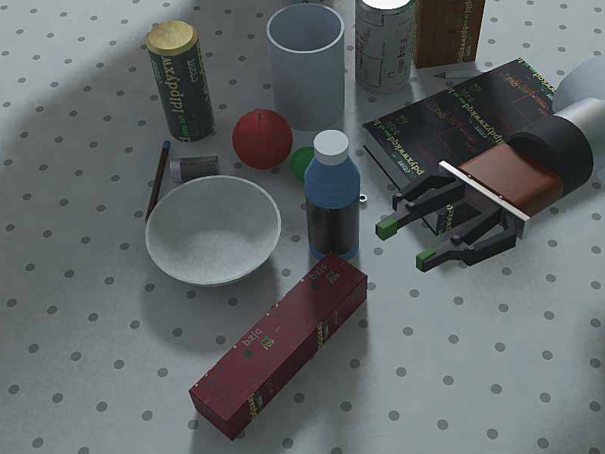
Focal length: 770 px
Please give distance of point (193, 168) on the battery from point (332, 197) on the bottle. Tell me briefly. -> About 20.2 cm, straight-line.
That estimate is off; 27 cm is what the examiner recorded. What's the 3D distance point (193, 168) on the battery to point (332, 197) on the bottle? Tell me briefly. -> 27 cm
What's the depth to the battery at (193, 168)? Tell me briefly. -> The depth is 109.9 cm.
